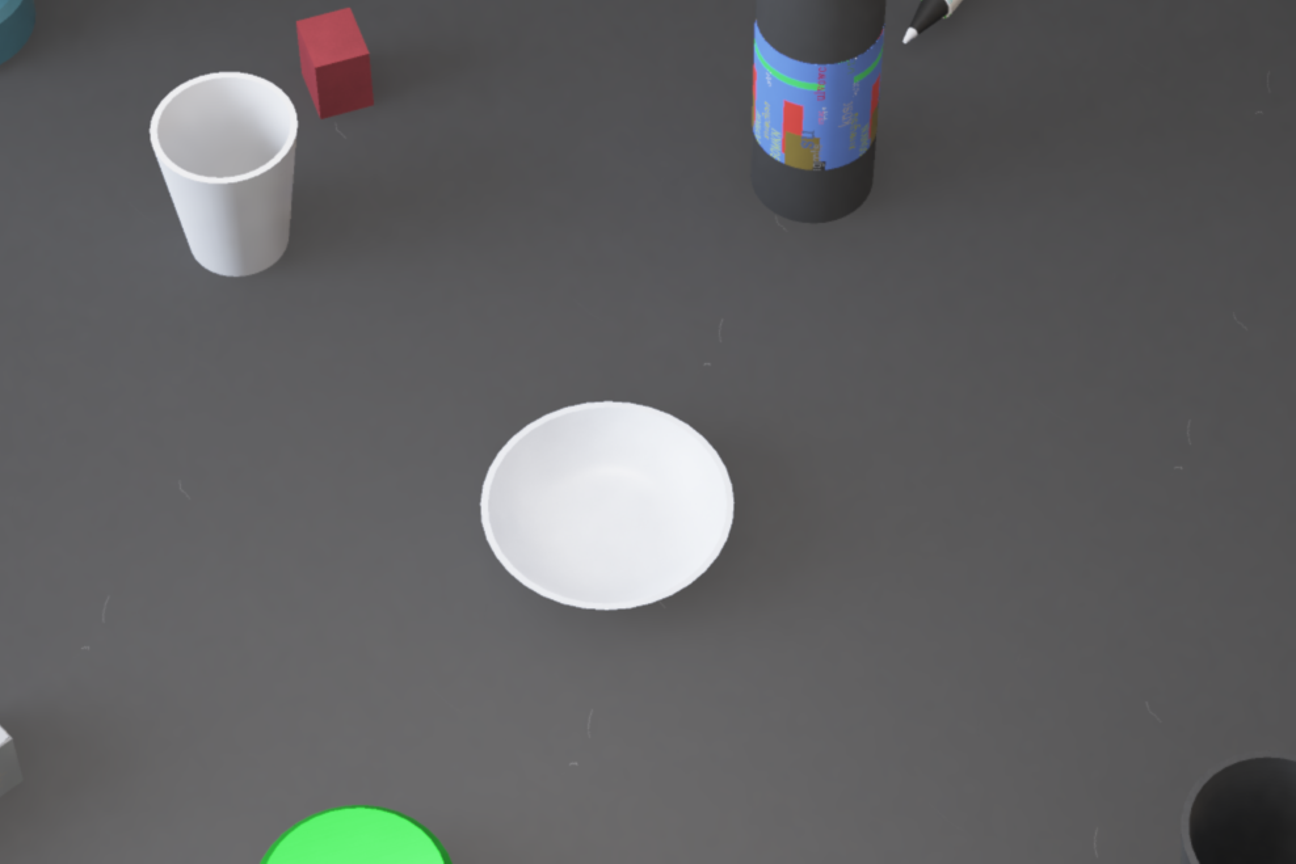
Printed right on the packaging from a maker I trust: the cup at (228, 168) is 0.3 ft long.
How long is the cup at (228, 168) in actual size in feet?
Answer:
0.3 ft
